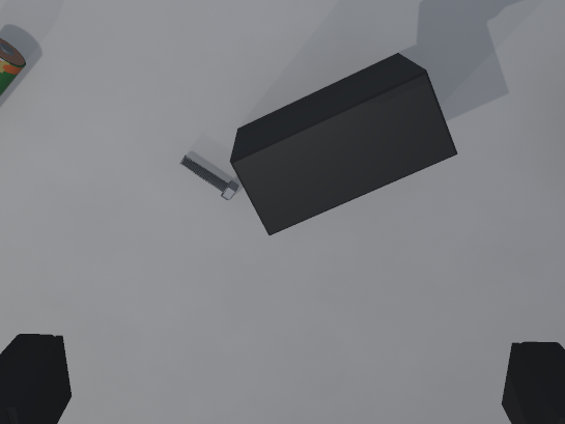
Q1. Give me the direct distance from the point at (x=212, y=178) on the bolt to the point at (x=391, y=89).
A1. About 10.9 centimeters

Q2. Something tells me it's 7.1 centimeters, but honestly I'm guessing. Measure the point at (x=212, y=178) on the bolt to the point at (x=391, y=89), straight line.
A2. About 10.9 centimeters

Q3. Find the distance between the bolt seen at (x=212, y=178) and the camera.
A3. About 29.4 centimeters

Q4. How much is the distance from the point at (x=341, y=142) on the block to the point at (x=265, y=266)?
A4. About 11 centimeters

